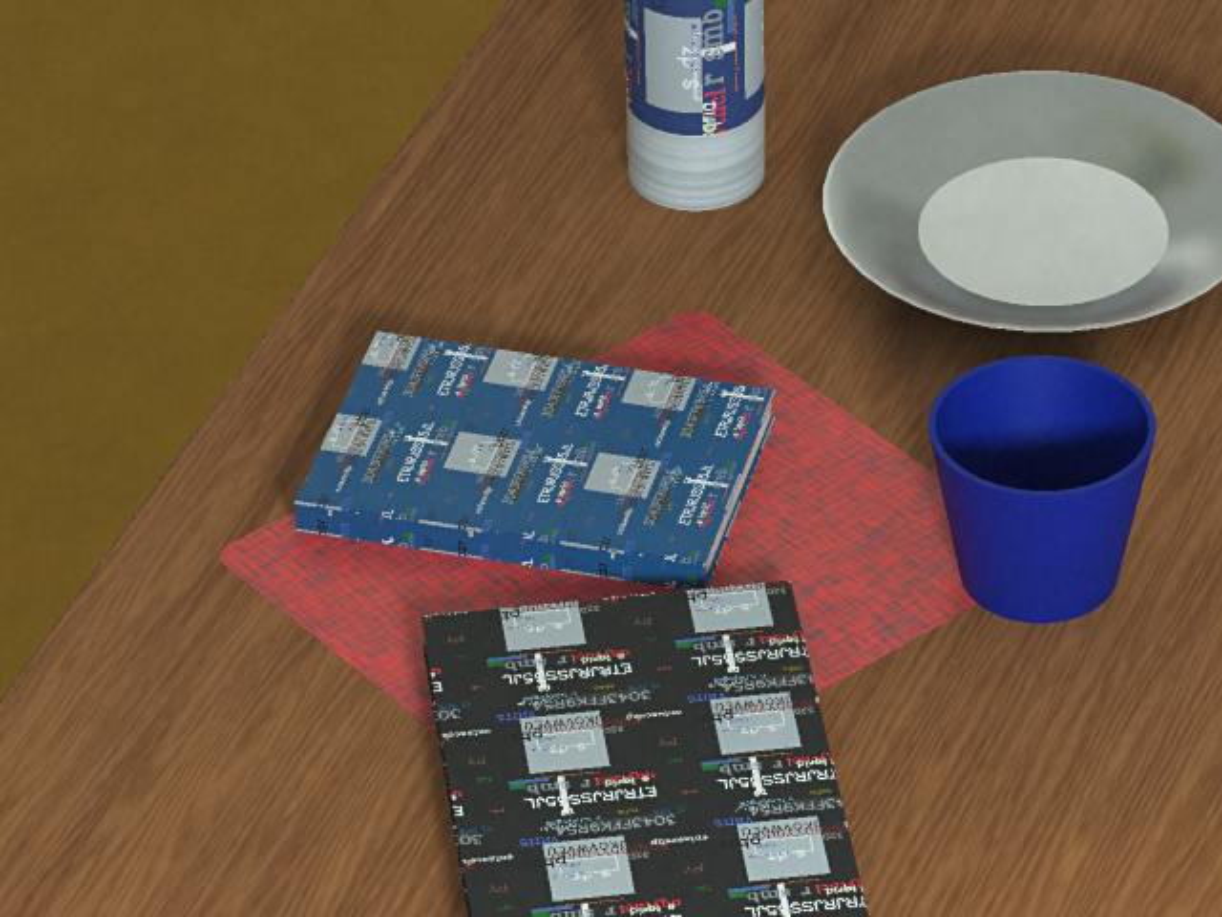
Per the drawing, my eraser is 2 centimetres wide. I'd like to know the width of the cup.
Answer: Width-wise, the cup comes in at 8 centimetres.
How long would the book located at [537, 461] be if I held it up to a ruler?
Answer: The span of the book located at [537, 461] along its longest direction is 18 centimetres.
